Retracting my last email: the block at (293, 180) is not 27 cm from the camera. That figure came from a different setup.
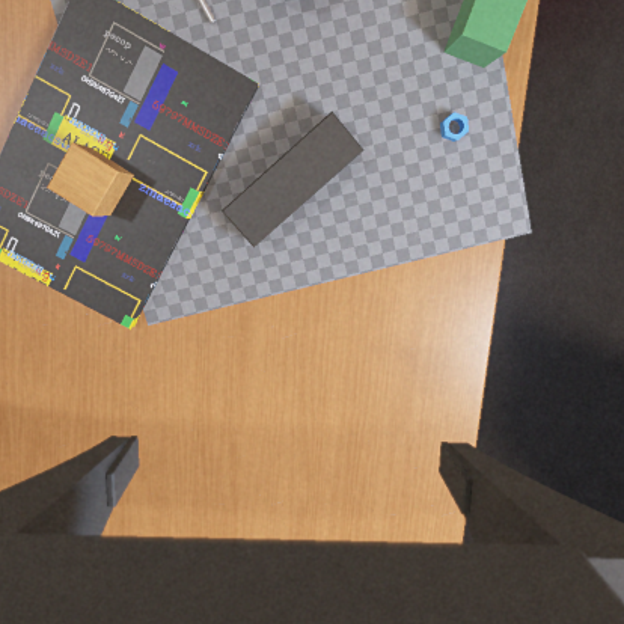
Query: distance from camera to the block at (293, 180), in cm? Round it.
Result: 37 cm
